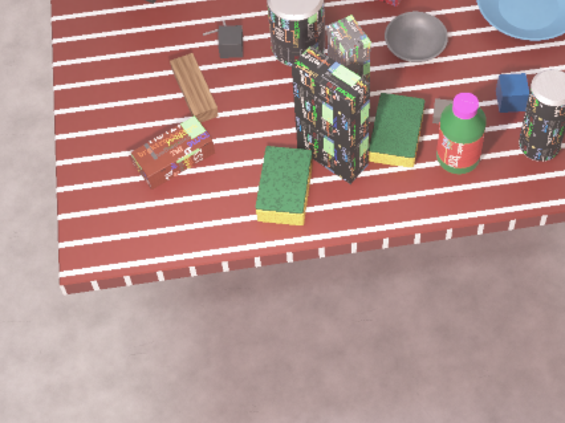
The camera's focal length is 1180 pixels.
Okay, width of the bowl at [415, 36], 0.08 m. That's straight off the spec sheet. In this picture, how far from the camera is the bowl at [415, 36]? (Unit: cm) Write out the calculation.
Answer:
Actual size ≈ 8.0 cm, as given
Edge pixels: (385, 37), (447, 37)
Size in pixels = 447 - 385 = 62 px
Depth = focal length * actual size / size in pixels = 1180 * 8.0 / 62 = 152.3 cm
